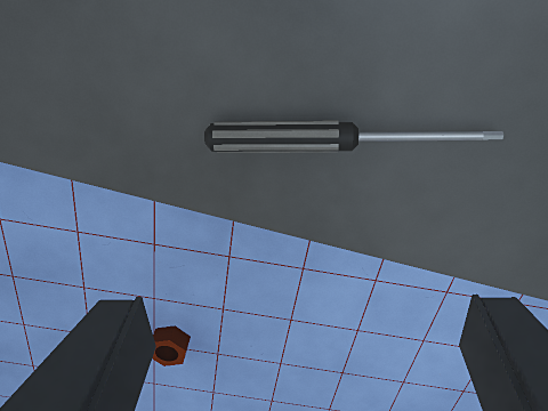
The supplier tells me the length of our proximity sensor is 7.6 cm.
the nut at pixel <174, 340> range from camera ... 31.8 cm
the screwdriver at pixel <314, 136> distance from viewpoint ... 21.9 cm
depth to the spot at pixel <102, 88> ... 23.2 cm
